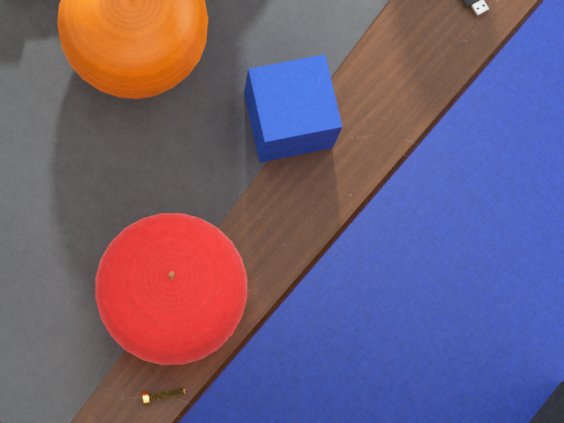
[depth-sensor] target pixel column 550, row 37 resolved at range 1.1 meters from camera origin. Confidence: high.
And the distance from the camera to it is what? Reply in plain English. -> The range from the camera to pixel column 550, row 37 is 1.1 meters.
